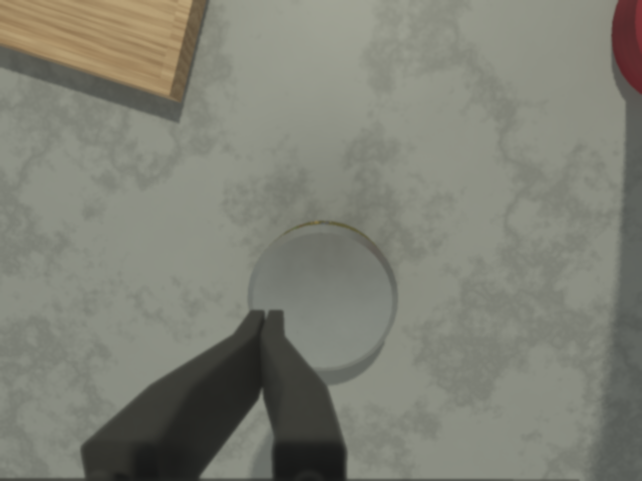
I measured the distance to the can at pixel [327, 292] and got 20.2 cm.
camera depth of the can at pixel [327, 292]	20.2 cm
